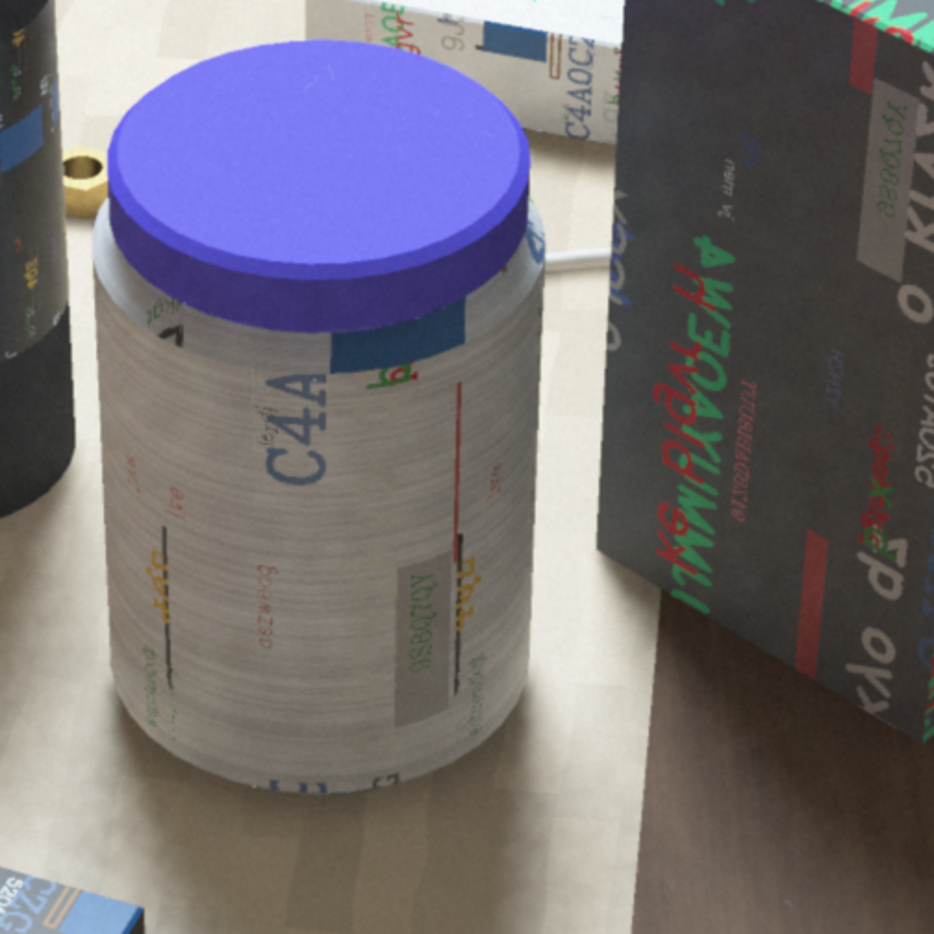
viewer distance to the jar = 69.6 centimeters.
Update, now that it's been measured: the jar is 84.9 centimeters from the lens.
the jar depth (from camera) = 84.9 centimeters.
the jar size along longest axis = 17.4 centimeters.
